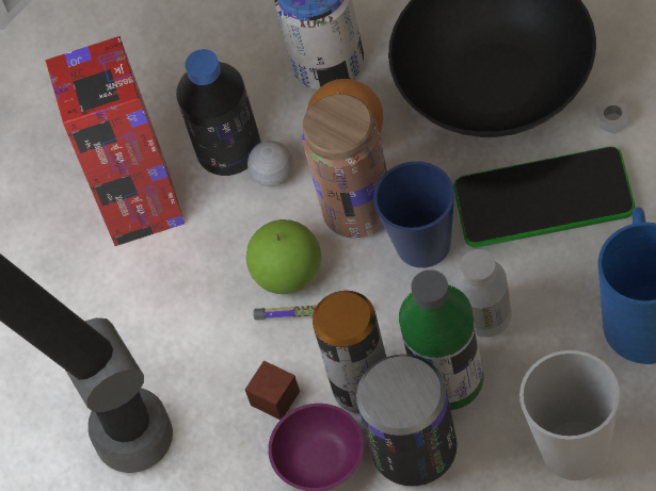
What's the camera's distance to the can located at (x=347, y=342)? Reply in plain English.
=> The can located at (x=347, y=342) is at a depth of 1.97m.
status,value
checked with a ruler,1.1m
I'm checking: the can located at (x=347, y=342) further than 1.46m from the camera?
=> No.
